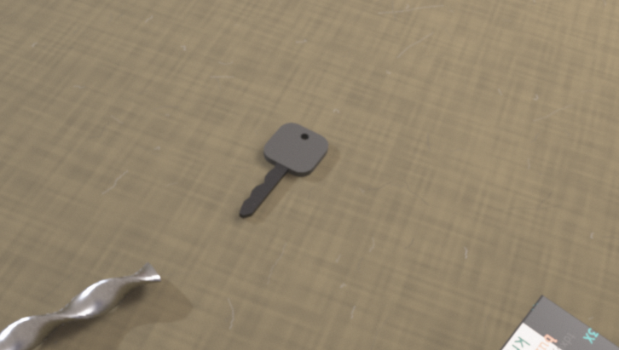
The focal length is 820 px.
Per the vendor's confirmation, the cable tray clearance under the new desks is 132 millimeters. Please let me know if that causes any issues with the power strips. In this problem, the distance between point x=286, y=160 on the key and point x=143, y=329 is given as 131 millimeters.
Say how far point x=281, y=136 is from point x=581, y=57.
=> 227 millimeters
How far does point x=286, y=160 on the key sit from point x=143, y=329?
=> 131 millimeters
